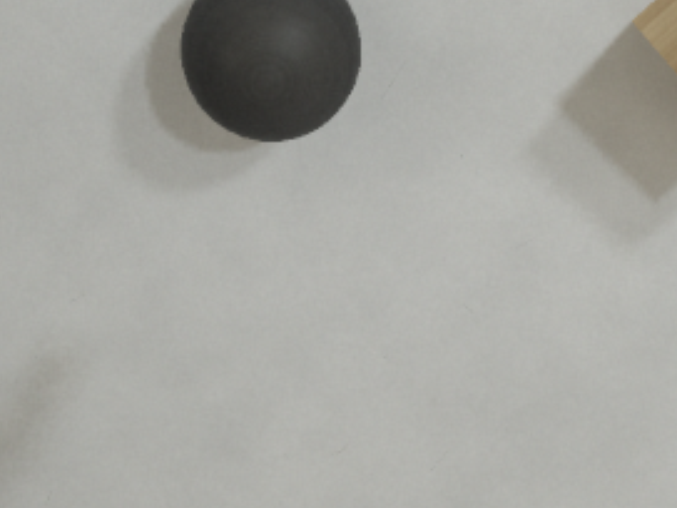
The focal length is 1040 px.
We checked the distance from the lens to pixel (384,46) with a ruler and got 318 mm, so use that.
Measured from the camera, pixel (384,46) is 318 mm away.
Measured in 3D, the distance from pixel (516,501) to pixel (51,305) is 193 mm.
